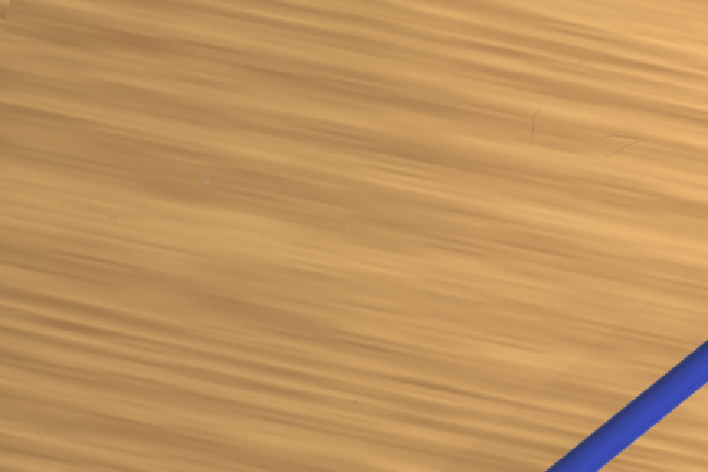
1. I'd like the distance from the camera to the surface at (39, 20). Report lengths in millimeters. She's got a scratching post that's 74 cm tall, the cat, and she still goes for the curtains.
720 mm.
